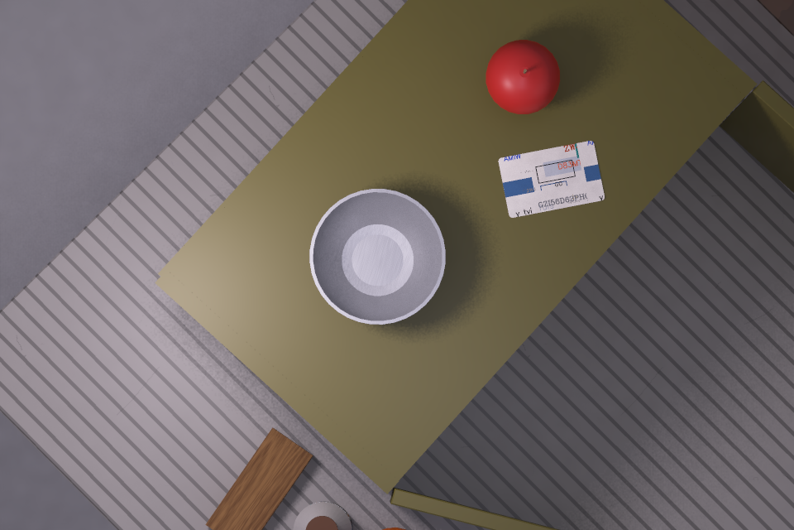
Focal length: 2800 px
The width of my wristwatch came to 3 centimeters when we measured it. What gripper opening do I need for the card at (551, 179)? About 5 centimeters.
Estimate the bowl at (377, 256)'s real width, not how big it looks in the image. The bowl at (377, 256): about 12 centimeters.
